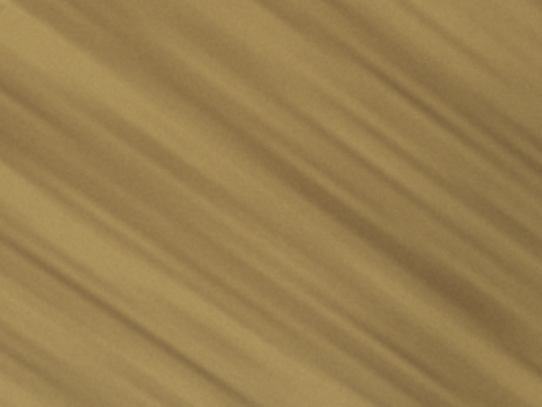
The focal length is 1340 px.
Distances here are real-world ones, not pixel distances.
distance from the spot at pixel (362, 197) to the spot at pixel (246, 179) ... 1.6 centimeters
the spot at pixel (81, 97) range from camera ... 17.9 centimeters
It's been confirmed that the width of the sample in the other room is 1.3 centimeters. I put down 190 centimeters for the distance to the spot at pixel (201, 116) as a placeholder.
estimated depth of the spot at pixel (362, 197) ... 18.2 centimeters
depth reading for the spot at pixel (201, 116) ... 17.9 centimeters
